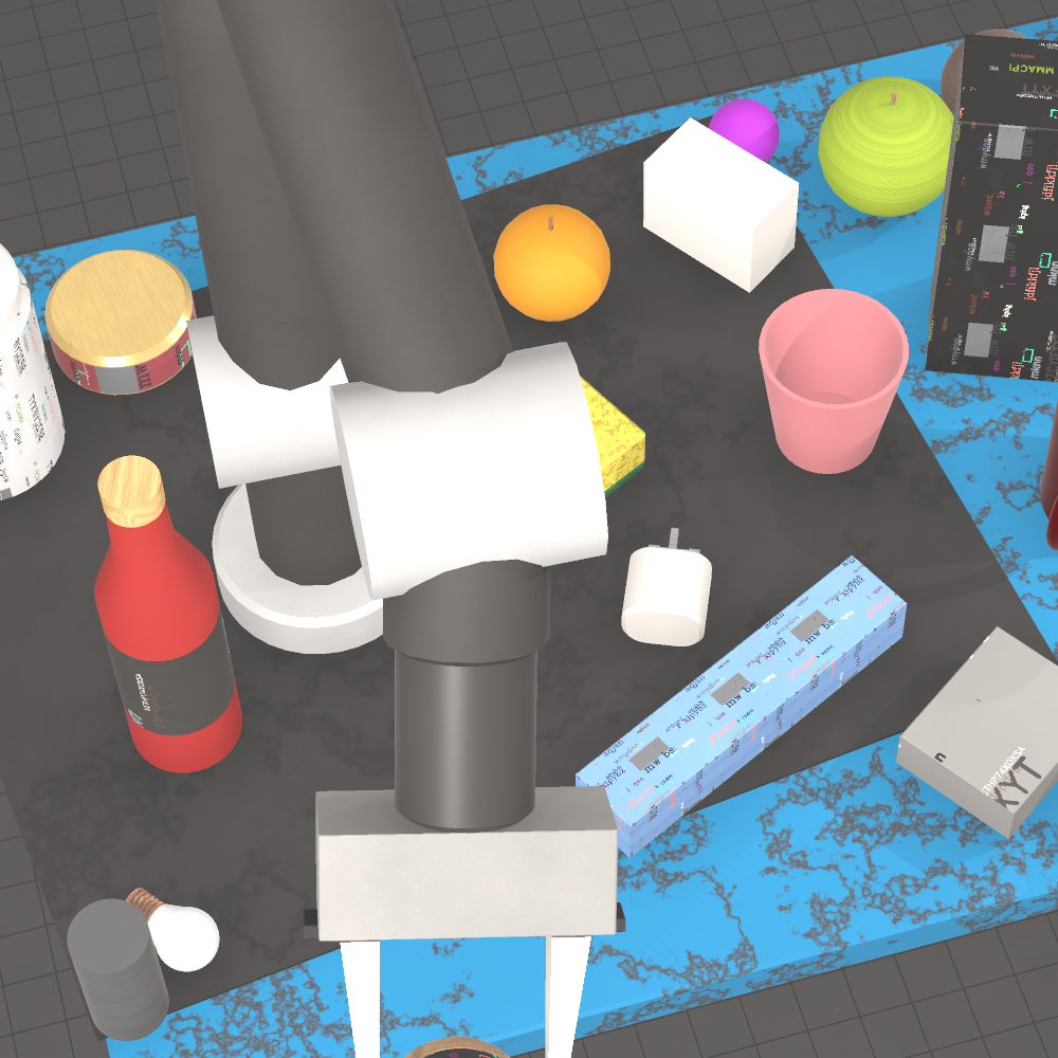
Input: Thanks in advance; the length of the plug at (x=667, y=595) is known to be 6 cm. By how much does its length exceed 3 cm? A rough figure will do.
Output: That would be 3 cm.
